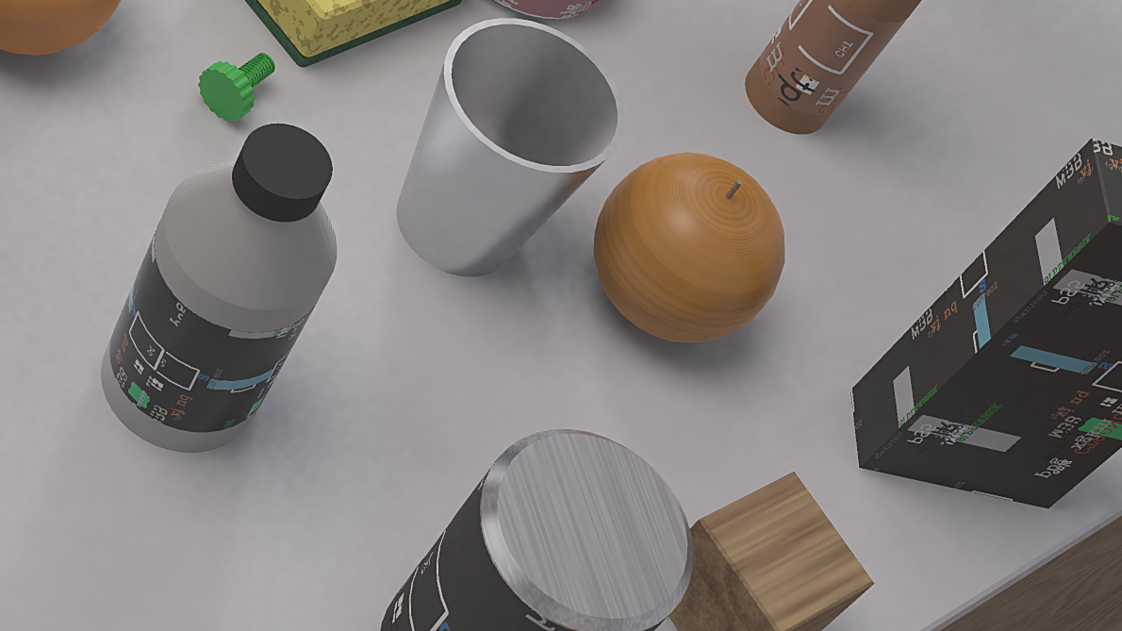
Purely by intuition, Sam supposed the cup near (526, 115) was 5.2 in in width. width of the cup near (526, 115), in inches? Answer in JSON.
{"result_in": 2.6}
